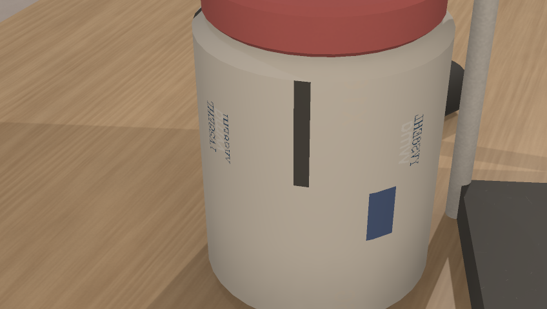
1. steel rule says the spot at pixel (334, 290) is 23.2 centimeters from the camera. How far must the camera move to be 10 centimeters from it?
That would be 13.2 centimeters.
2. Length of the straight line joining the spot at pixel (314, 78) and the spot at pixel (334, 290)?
I get 7 centimeters.
